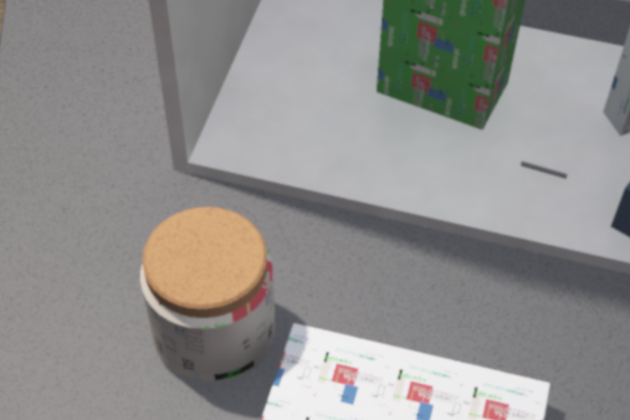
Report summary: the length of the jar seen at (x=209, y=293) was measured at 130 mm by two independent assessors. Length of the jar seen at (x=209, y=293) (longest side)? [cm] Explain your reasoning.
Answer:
Actual size ≈ 13.0 cm (from the question)
Answer: 13.0 cm
